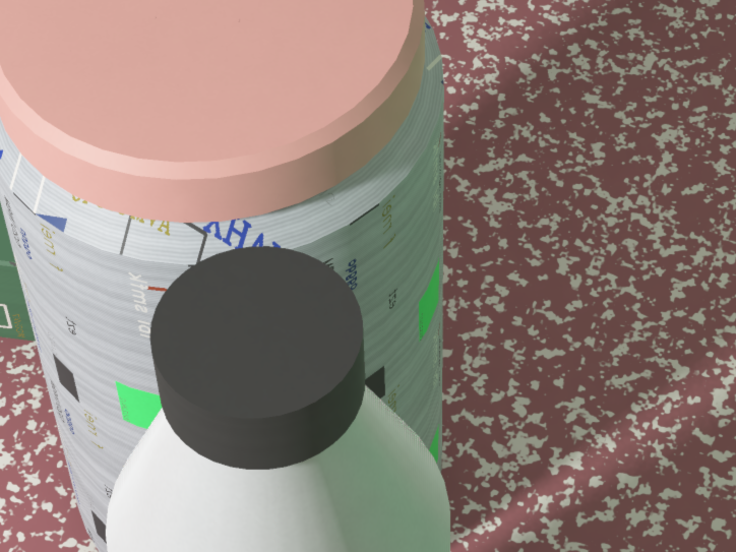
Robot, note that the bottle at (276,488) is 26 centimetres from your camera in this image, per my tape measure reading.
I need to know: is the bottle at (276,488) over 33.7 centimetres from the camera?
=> no
